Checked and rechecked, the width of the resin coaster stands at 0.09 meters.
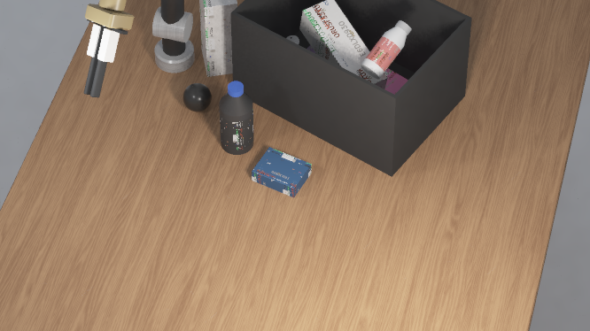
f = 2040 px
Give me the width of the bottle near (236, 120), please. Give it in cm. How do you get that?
Distance from the camera ≈ 388.1 cm
Endpoints: (220, 118), (253, 117)
Size in pixels = sqrt((253 - 220)^2 + (118 - 117)^2) = 33 px
Actual size = distance from the camera * size in pixels / focal length = 388.1 * 33 / 2040 = 6.3 cm
